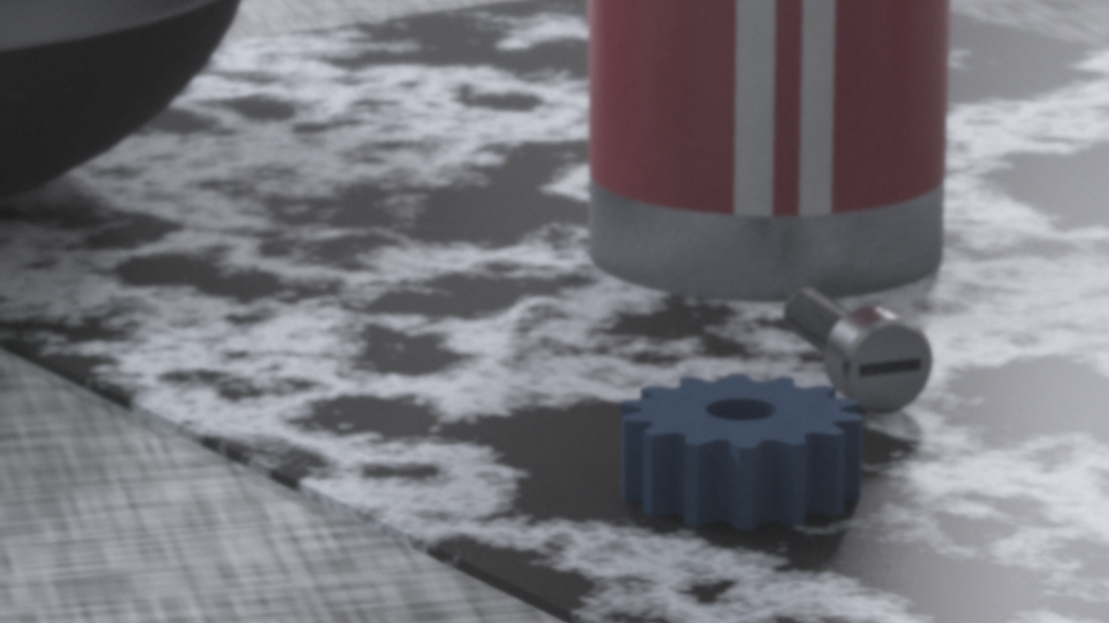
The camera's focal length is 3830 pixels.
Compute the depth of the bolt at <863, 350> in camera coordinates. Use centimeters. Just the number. 58.1
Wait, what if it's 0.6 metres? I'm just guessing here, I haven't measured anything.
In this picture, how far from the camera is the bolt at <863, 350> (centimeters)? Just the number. 58.1
